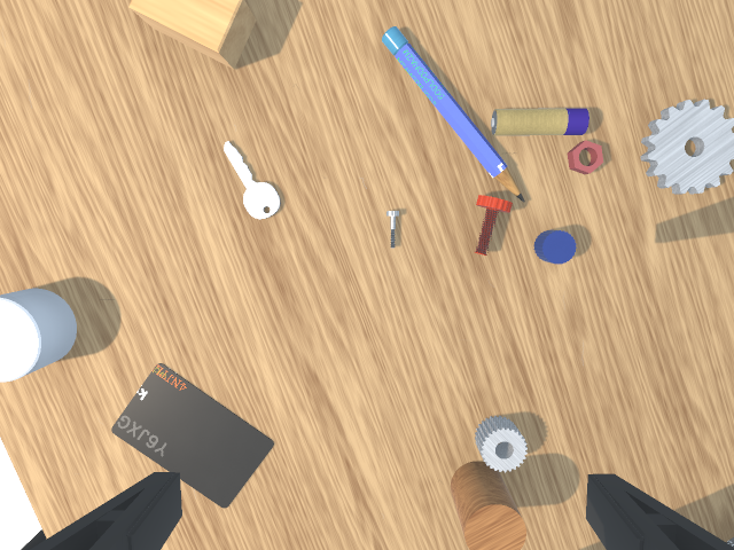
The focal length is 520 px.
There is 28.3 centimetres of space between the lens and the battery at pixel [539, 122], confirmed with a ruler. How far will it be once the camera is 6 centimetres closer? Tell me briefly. That would be 22.3 centimetres.
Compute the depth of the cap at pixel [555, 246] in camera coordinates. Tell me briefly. The camera is separated from the cap at pixel [555, 246] by 29 centimetres.
